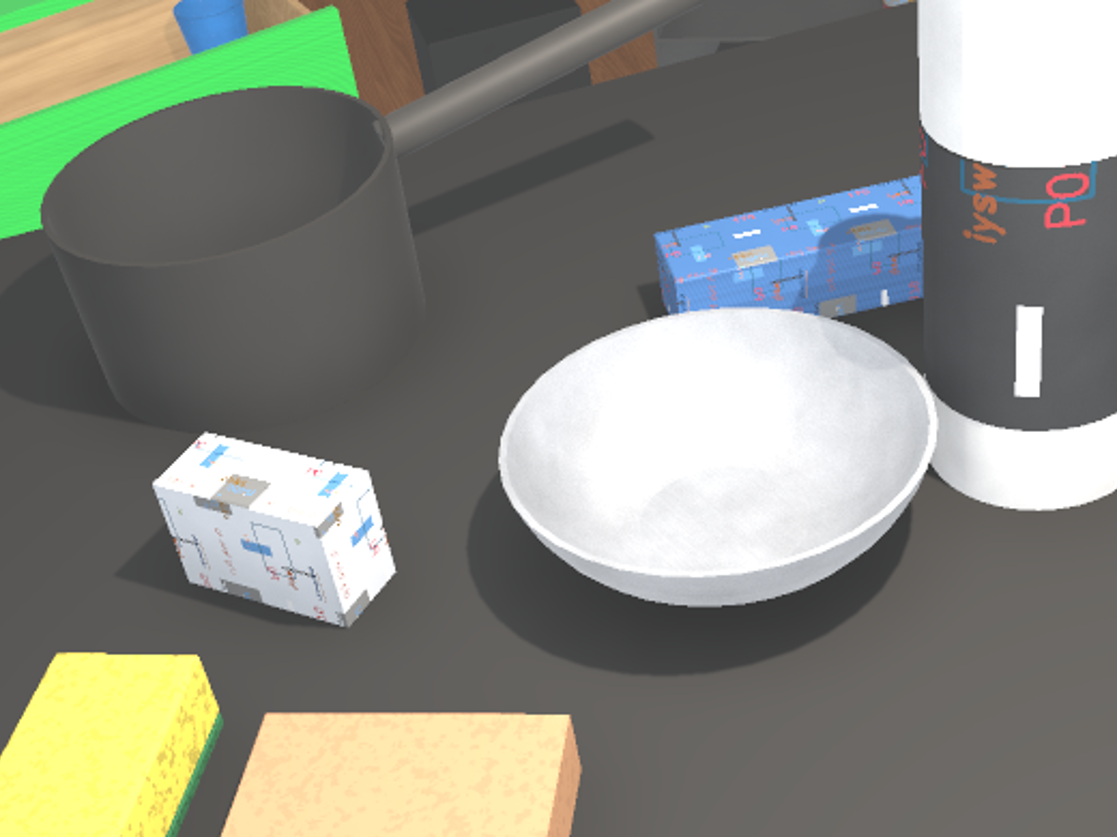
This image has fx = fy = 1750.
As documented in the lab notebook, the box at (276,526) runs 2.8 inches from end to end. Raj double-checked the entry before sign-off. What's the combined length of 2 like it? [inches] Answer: 5.6
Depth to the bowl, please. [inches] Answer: 21.9
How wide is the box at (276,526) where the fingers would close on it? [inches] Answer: 1.9
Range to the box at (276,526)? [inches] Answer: 20
